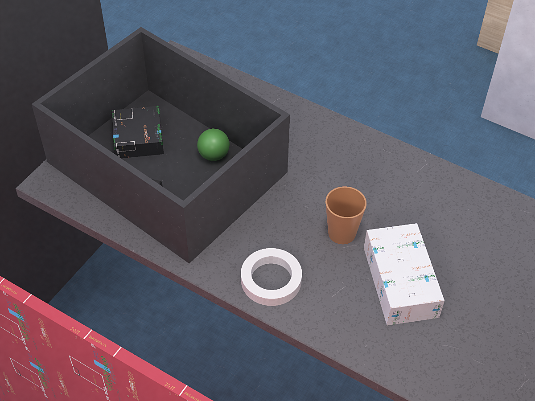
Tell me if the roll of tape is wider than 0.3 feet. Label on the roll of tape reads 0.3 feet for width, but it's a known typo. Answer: Yes
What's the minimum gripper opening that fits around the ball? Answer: Roughly 0.2 feet
